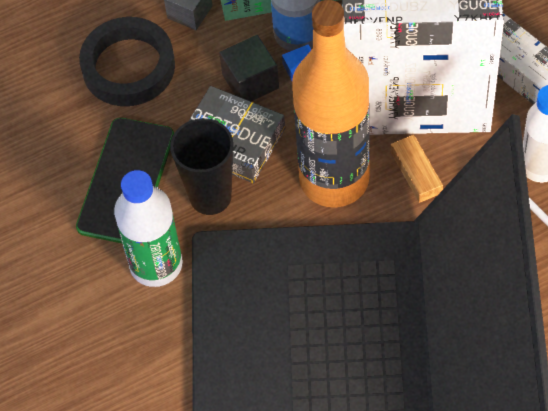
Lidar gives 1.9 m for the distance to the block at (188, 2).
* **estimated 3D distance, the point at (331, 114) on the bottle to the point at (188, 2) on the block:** 0.33 m.
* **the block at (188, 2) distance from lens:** 1.9 m.
